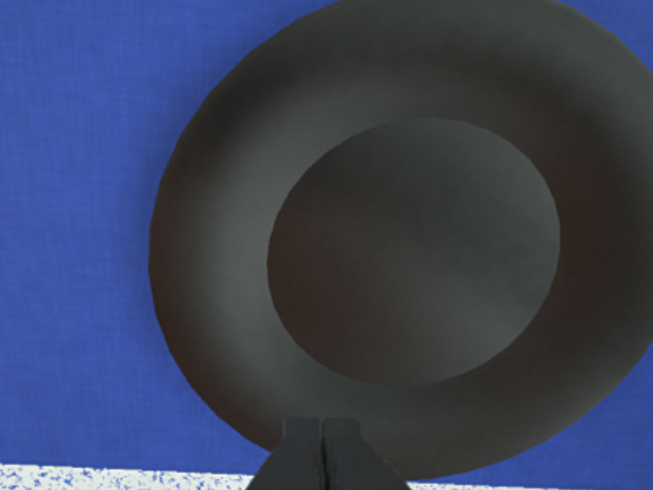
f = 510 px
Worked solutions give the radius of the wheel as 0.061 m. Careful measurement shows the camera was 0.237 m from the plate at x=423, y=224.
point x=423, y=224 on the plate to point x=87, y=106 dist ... 0.156 m
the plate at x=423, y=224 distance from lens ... 0.237 m
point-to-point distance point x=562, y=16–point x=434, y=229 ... 0.098 m
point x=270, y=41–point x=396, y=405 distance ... 0.191 m
